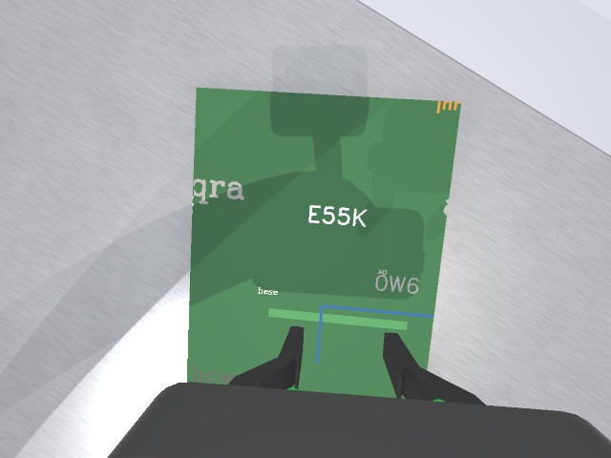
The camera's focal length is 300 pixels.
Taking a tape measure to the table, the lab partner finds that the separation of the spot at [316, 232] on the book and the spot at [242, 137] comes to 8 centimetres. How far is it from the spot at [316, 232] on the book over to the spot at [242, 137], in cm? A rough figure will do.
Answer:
8 centimetres
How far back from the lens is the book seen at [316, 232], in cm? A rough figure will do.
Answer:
20 centimetres
